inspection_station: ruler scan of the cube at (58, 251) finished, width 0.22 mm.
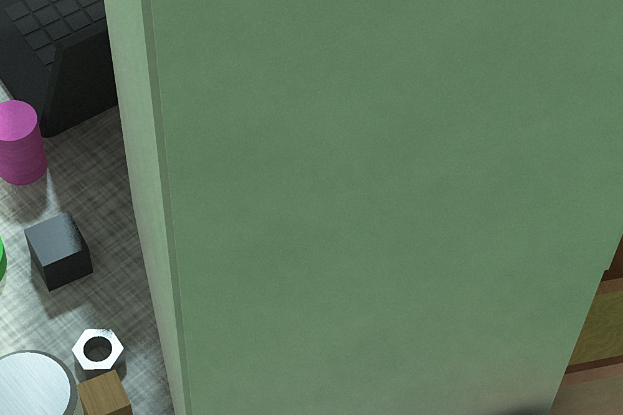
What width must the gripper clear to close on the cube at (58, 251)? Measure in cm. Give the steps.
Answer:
0.22 mm can't be right, so I'll go by the picture.
Distance ≈ 103.3 cm
Opposite edges: (34, 261), (84, 239)
Apparent size = √((84 - 34)² + (261 - 239)²) = 55 px
Focal length ≈ 1410 px
True size = distance · apparent size / focal length = 103.3 · 55 / 1410 = 4.0 cm
